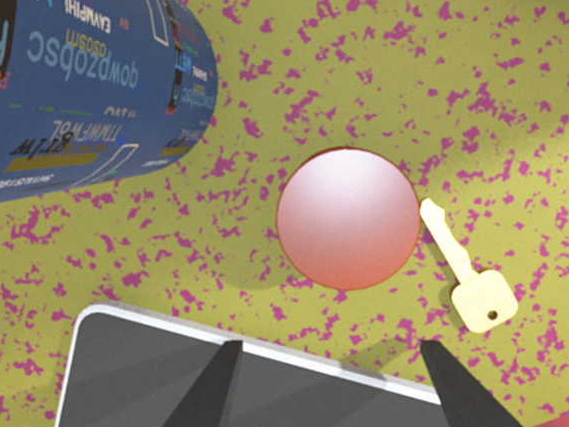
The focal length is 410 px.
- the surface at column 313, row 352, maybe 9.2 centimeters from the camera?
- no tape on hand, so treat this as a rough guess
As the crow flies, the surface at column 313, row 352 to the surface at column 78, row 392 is 8.8 centimeters.
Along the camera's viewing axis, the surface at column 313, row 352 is 15.7 centimeters out.
